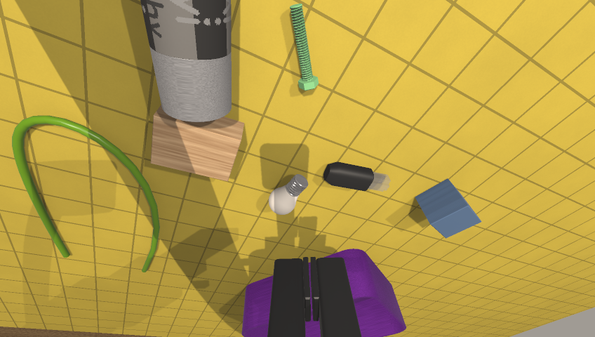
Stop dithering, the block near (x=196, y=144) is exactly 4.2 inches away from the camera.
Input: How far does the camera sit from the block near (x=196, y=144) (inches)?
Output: The block near (x=196, y=144) sits 4.2 inches from the camera.
